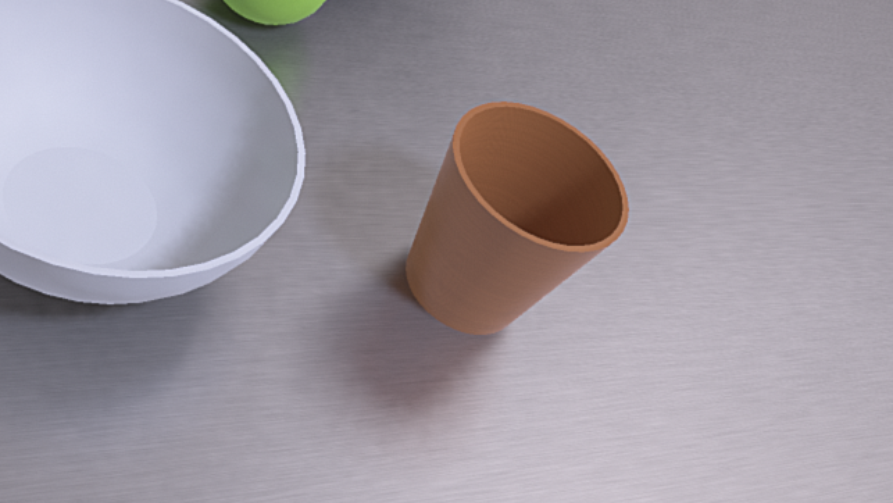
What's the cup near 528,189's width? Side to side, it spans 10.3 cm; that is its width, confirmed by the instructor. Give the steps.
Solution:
Real size = 10.3 cm (your figure)
There's nothing to calculate: the width is 10.3 cm.
